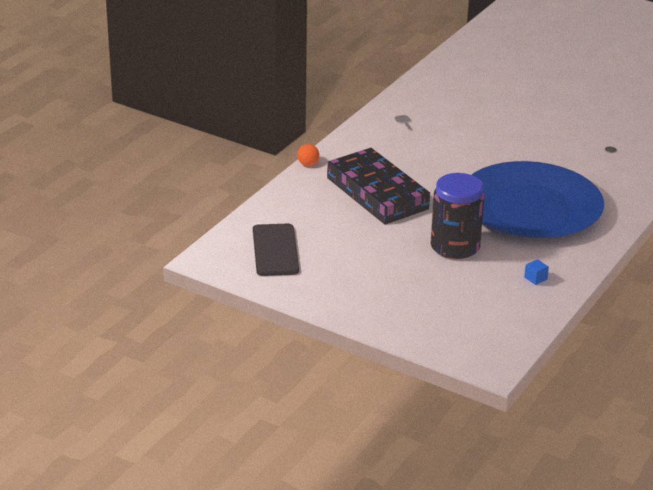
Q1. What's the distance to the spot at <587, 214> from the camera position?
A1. approximately 2.74 m

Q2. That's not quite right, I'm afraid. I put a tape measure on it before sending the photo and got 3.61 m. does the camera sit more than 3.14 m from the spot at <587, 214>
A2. yes

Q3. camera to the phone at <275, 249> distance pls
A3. approximately 3.48 m

